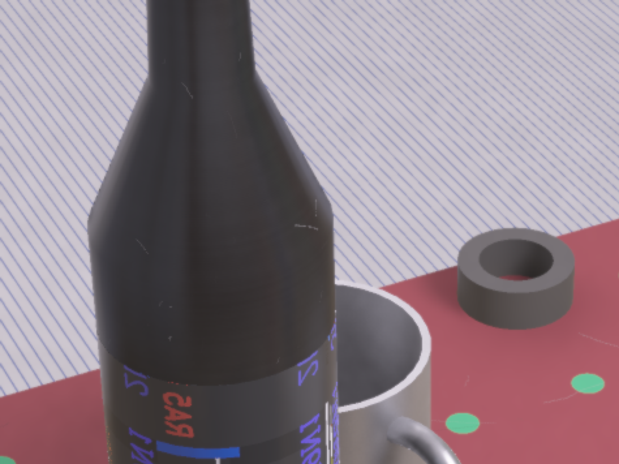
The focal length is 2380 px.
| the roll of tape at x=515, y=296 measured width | 1.9 in |
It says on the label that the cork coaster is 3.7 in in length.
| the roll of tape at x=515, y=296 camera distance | 39.3 in |
